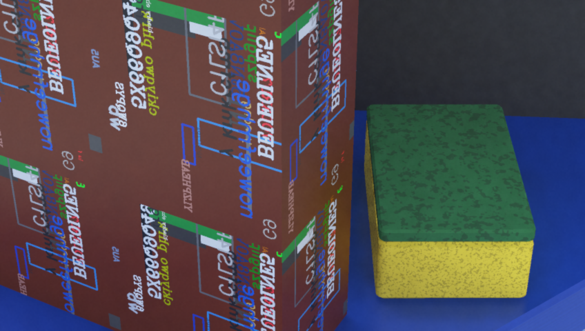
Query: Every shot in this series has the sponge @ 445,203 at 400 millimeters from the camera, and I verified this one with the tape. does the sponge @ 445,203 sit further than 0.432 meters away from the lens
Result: no
